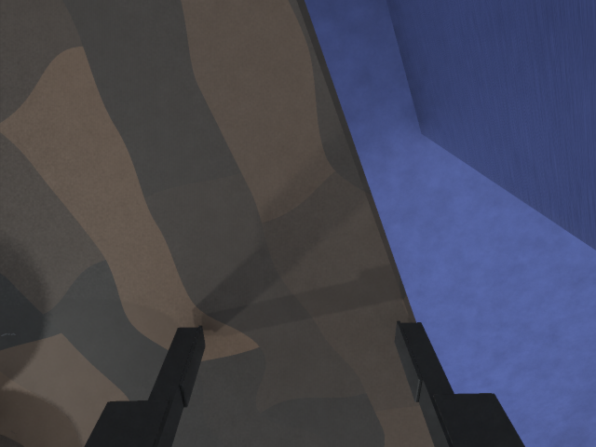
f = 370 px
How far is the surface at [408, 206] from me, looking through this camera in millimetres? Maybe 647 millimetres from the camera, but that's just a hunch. 1066
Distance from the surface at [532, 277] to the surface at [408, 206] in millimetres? 497
